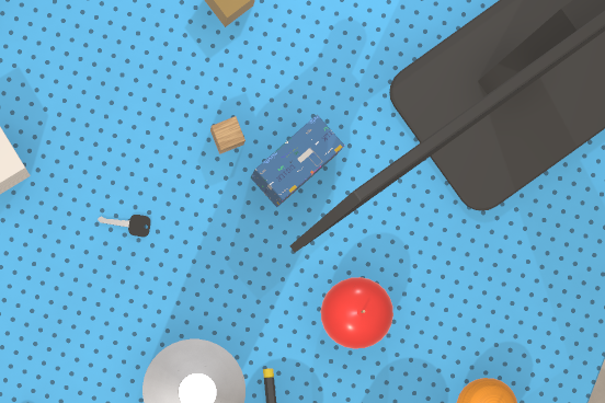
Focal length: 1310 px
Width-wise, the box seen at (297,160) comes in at 0.04 m.
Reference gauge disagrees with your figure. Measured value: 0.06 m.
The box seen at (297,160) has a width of 0.06 m.
